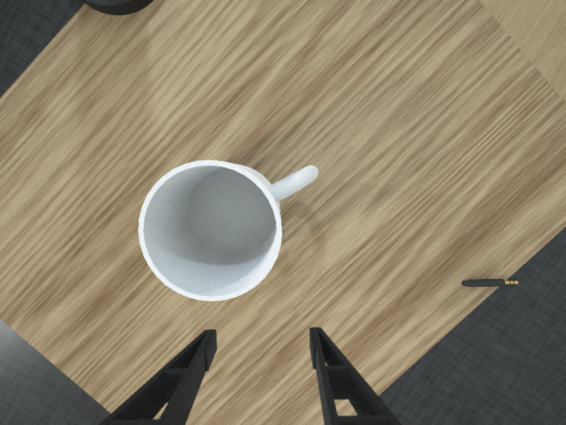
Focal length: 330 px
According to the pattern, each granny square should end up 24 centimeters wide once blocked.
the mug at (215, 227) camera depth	30.2 centimeters.
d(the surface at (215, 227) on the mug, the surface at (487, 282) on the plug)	25.8 centimeters.
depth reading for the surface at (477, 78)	29.4 centimeters.
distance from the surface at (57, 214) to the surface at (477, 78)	39.5 centimeters.
